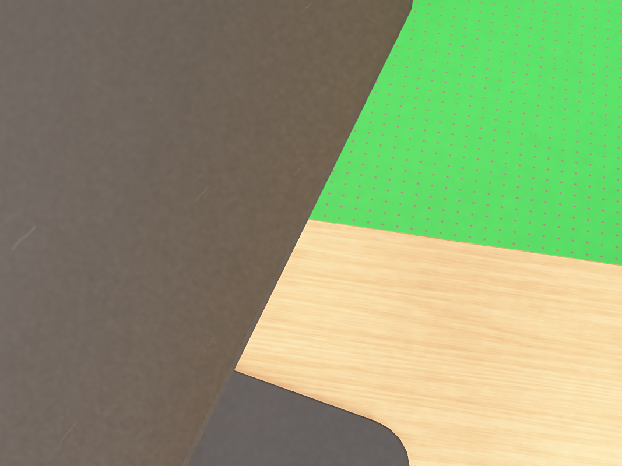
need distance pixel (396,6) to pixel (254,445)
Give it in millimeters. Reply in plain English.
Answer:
As the crow flies, pixel (396,6) to pixel (254,445) is 227 millimetres.
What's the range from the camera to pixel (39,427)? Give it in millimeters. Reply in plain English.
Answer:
Seen from the camera, pixel (39,427) lies at a depth of 356 millimetres.
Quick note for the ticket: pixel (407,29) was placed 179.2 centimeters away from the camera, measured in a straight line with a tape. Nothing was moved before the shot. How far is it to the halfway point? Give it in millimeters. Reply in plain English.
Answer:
It works out to 896 millimetres.
